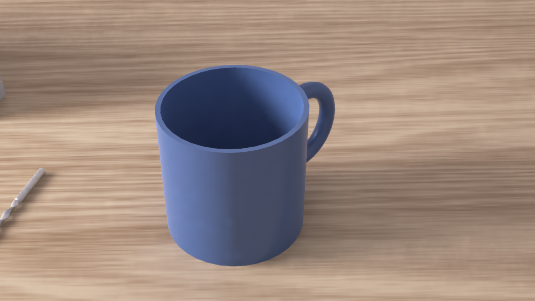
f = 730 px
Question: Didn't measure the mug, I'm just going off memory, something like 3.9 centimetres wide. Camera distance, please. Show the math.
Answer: Actual span: about 8.6 cm
Edge pixels: (158, 145), (305, 183)
Span in pixels = sqrt((305 - 158)^2 + (183 - 145)^2) = 152 px
Depth = focal length * actual span / span in pixels = 730 * 8.6 / 152 = 41.3 cm
